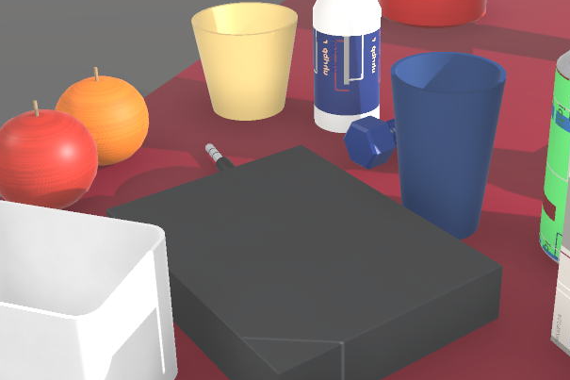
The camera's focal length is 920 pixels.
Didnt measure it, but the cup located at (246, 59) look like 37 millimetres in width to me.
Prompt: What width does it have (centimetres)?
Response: Roughly 6.9 cm

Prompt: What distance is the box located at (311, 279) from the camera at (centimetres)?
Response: Roughly 46.9 cm

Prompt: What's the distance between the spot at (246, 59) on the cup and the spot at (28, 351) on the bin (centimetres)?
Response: Roughly 35.5 cm

